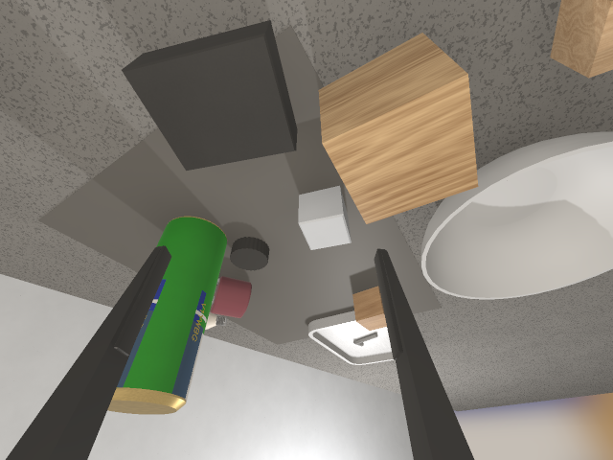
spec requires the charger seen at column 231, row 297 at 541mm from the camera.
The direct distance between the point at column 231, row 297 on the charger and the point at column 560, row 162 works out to 290mm.
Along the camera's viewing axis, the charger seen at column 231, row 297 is 278mm out.
